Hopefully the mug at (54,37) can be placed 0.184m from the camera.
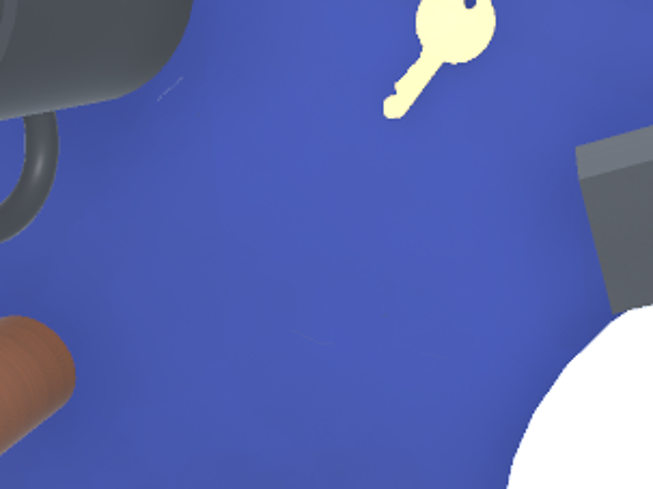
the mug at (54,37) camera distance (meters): 0.207
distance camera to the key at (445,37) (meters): 0.249
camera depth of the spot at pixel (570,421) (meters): 0.259
